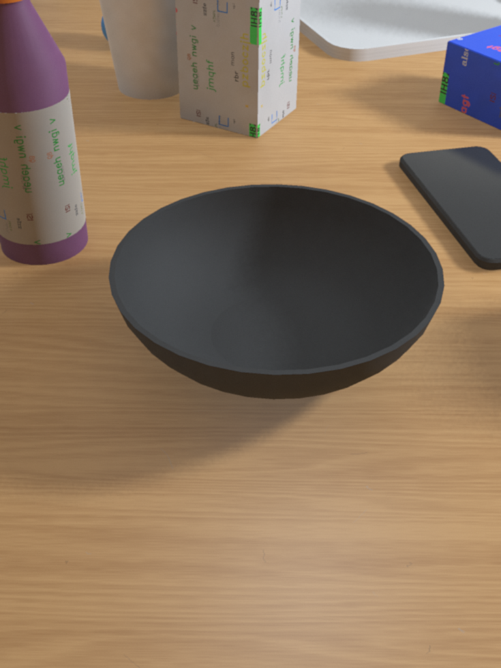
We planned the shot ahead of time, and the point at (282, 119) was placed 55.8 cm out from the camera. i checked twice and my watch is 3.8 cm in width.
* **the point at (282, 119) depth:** 55.8 cm.
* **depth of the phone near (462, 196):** 46.9 cm.
